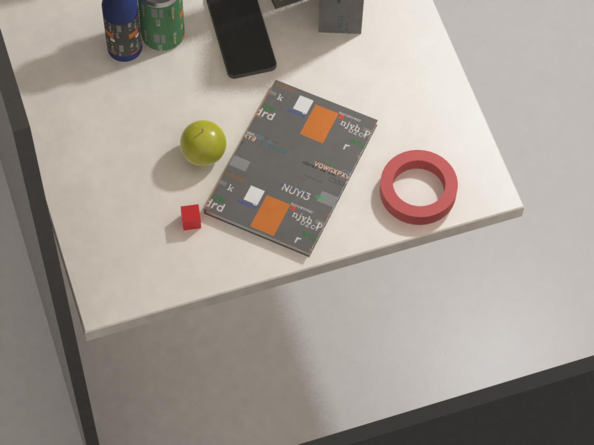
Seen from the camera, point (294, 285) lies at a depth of 3.23 meters.
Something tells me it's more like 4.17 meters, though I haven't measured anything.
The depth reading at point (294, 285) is 3.23 meters.
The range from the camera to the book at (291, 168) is 2.62 meters.
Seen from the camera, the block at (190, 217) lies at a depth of 2.57 meters.
